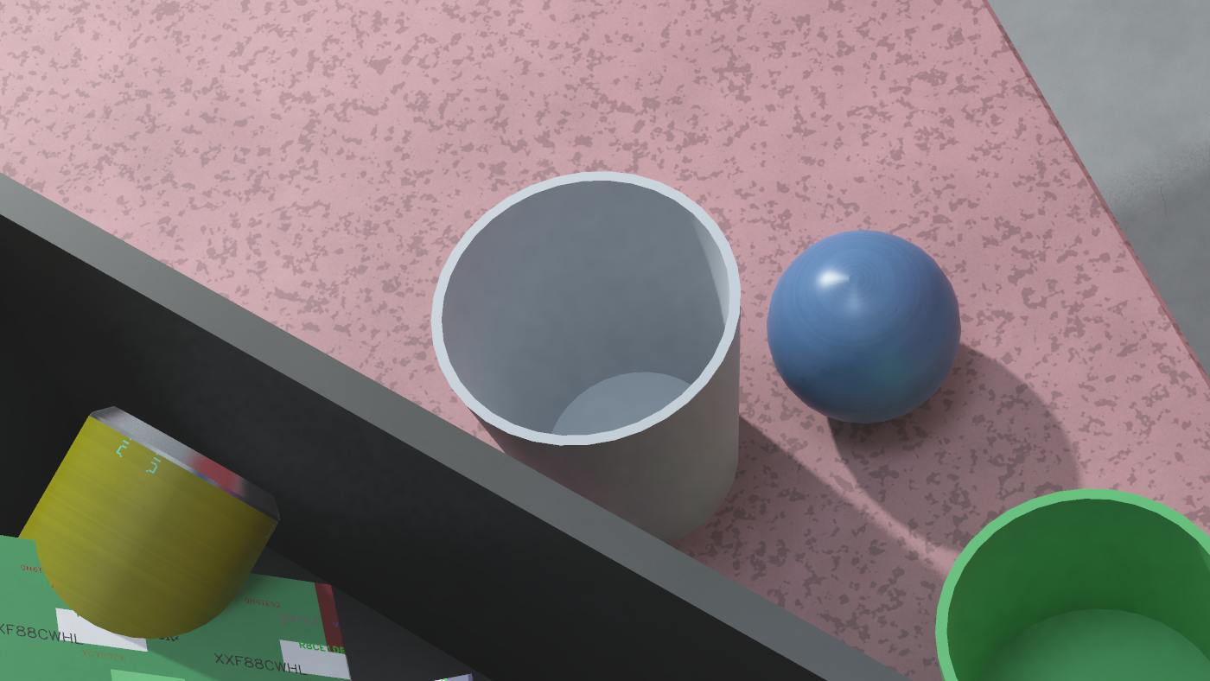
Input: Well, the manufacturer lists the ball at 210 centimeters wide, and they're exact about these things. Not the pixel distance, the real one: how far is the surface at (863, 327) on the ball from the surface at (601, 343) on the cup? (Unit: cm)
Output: about 8.9 centimeters
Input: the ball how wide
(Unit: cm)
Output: About 5.6 centimeters, going by the photo. Is 210 centimeters a typo?
